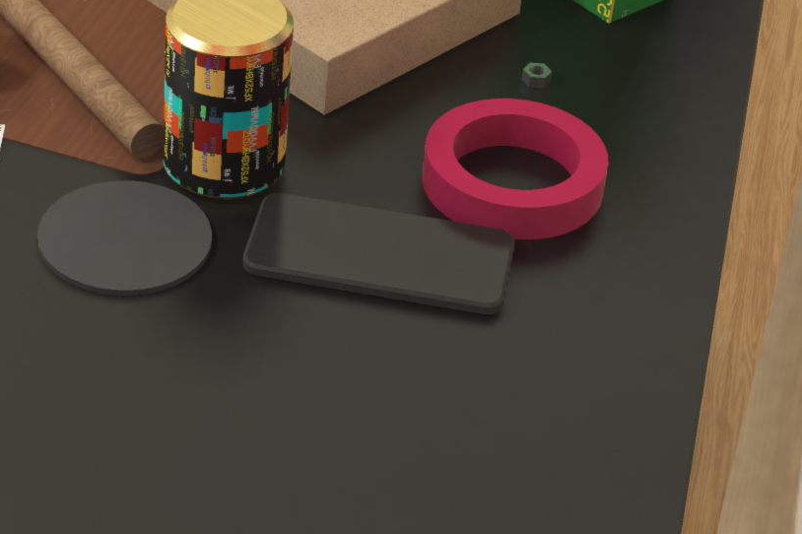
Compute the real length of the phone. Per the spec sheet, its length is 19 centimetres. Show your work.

Physical span ≈ 19.0 cm (from the question)
No estimate is needed, so the answer is 19.0 cm.
